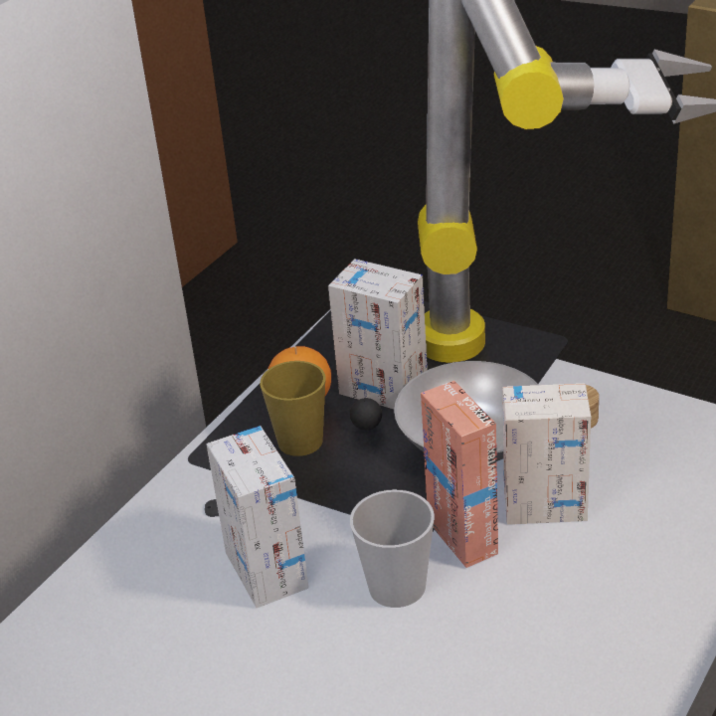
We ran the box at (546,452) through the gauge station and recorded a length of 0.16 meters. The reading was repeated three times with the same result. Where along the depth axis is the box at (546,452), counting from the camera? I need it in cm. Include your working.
Physical span ≈ 16.0 cm, as given
Opposite edges: (546, 384), (548, 523)
Apparent span = √((548 − 546)² + (523 − 384)²) = 139 px
Focal length ≈ 1400 px
Distance from the camera = focal length × physical span ÷ apparent span = 1400 × 16.0 ÷ 139 = 161.2 cm
